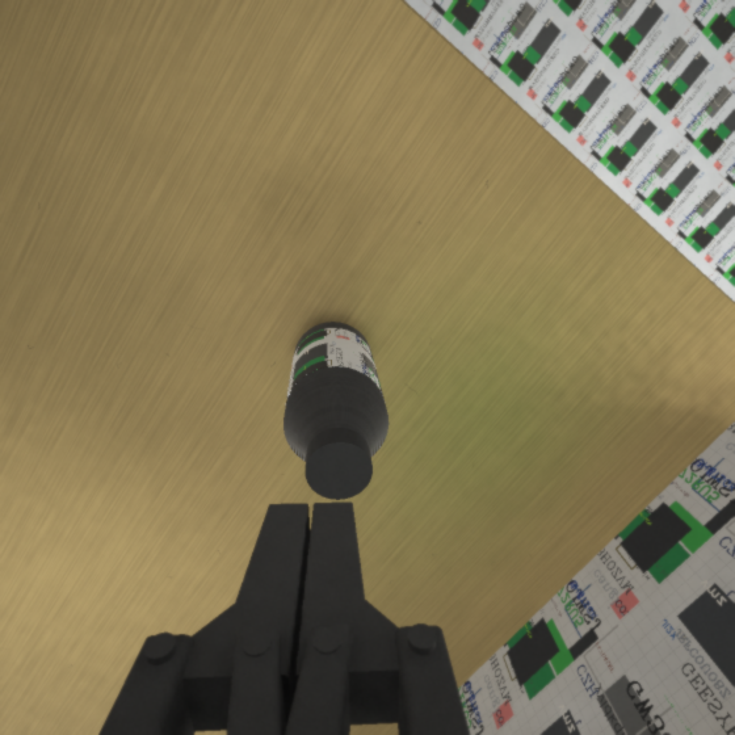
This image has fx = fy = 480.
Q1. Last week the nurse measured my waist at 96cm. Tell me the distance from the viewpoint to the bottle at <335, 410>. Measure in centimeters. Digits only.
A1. 22.7

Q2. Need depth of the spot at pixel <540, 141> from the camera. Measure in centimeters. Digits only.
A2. 29.9

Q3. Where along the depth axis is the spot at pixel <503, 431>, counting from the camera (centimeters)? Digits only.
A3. 37.5

